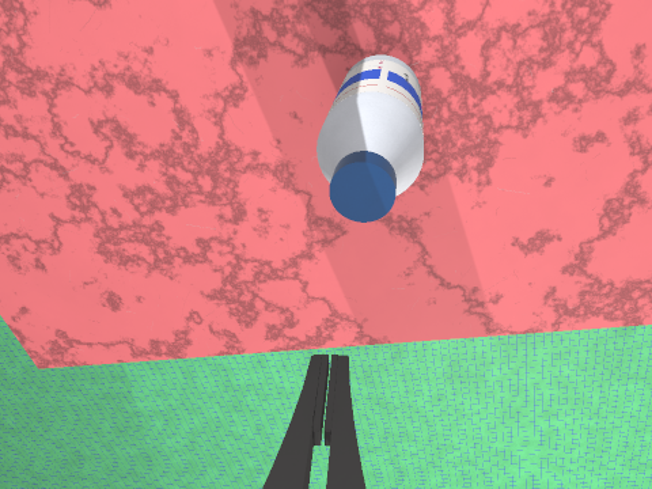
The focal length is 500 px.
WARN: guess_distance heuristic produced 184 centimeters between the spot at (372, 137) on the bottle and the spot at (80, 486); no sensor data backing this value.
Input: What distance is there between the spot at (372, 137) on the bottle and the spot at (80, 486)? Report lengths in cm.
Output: 244 centimeters
